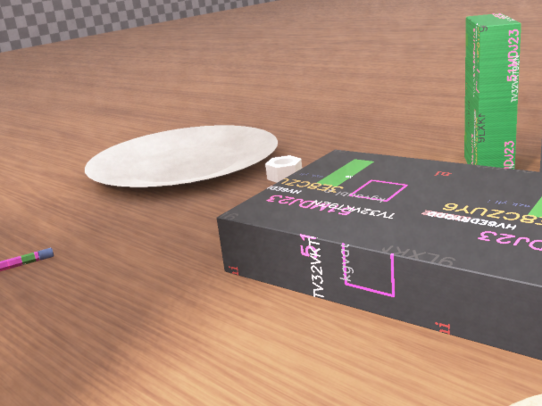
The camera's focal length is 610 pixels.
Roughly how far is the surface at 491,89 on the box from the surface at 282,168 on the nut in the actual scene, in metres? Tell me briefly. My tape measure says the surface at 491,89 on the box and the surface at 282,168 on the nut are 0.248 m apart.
0.248 m

